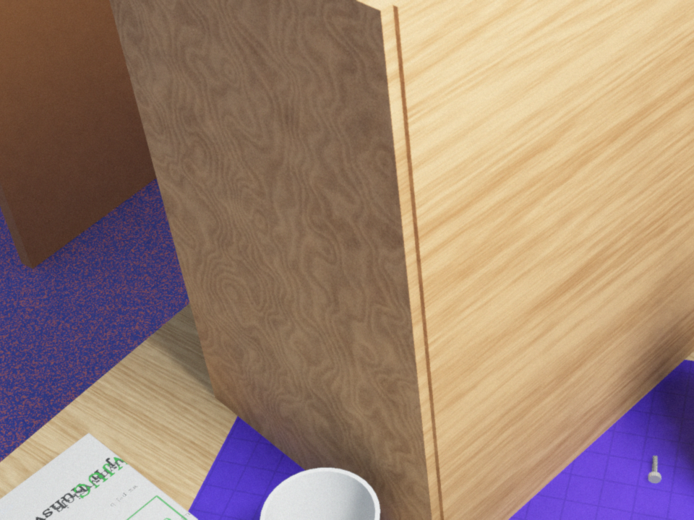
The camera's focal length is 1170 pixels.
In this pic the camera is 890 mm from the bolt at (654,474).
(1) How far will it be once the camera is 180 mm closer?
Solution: 710 mm
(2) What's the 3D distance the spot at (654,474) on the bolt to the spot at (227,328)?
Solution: 346 mm
